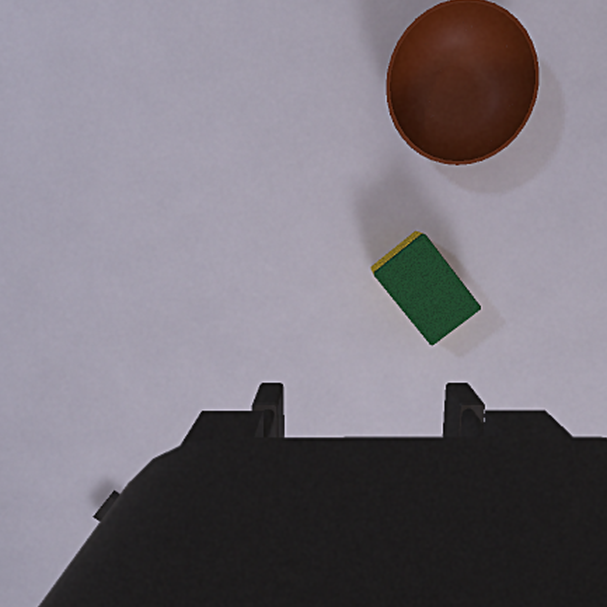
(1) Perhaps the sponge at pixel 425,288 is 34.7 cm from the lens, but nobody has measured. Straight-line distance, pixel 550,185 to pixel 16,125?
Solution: 48.7 cm
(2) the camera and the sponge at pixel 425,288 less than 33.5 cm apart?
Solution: no
